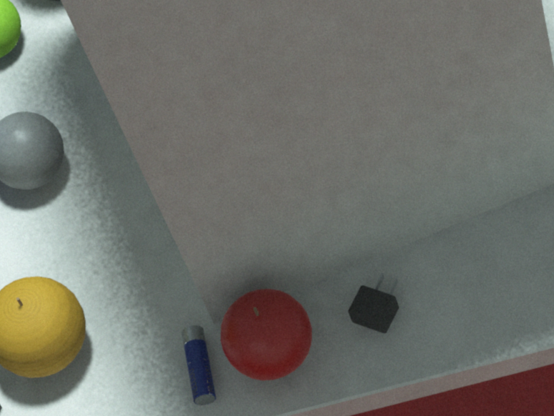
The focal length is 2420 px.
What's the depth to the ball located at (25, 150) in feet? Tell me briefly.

The z-distance from the camera to the ball located at (25, 150) is 6.7 feet.

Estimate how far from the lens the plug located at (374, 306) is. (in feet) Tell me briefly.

Along the camera's viewing axis, the plug located at (374, 306) is 6.4 feet out.

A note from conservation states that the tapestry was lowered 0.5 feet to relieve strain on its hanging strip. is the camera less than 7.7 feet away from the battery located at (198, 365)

Yep

